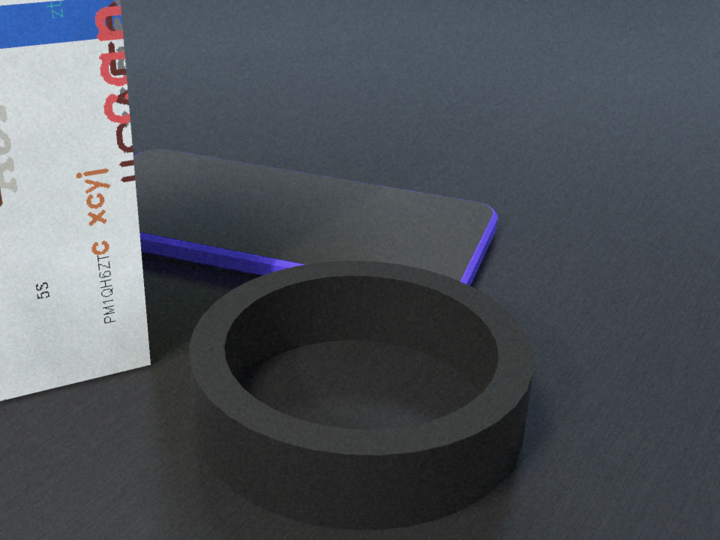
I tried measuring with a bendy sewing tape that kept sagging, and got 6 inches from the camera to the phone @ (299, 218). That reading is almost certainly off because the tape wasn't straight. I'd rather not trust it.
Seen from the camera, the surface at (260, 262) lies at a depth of 14 inches.
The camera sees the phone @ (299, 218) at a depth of 15 inches.
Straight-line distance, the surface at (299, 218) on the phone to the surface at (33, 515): 6 inches.
